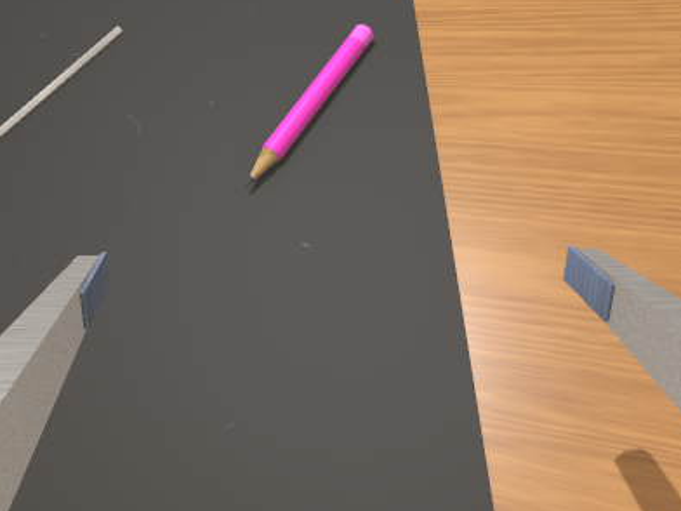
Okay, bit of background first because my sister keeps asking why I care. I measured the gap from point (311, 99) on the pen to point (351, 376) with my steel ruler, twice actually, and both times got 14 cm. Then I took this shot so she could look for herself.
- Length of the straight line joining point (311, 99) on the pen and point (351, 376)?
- 14 cm
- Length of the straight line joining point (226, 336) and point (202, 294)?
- 2.5 cm
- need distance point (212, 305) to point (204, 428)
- 5.4 cm
